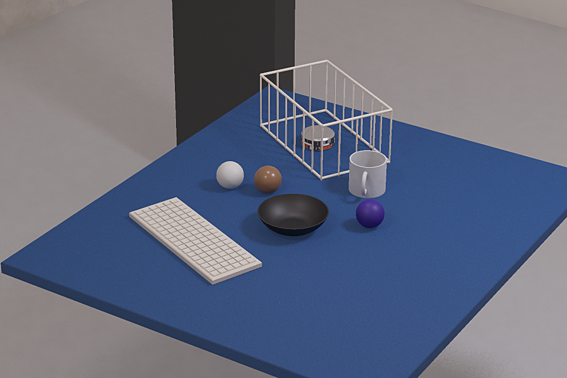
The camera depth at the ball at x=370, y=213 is 3.43 m.
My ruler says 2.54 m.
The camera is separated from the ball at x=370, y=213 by 2.54 m.
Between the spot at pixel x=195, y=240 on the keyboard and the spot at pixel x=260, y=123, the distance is 0.46 m.
